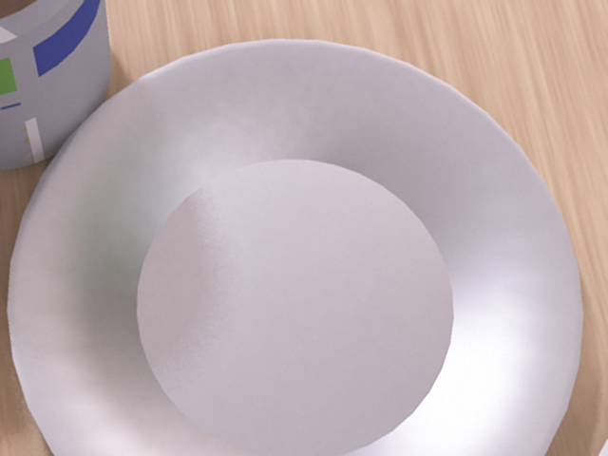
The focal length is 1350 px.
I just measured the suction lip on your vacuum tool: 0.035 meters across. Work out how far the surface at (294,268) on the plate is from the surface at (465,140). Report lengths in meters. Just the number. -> 0.074
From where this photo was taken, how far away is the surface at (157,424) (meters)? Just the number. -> 0.425
